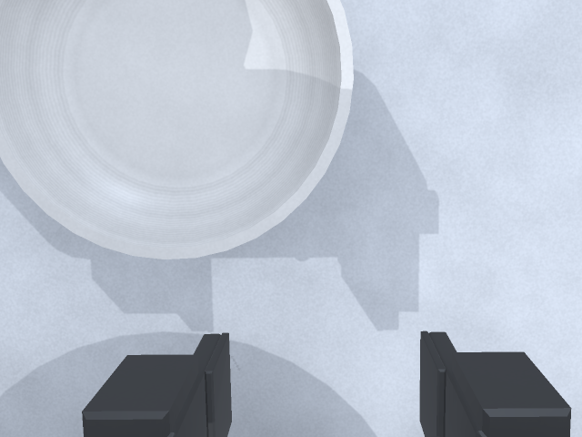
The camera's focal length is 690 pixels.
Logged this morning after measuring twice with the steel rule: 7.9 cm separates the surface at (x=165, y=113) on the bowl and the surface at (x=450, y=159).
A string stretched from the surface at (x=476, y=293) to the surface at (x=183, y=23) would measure 11 cm.
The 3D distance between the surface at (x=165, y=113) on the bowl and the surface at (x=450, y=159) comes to 7.9 cm.
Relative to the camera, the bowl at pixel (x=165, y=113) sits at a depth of 18.8 cm.
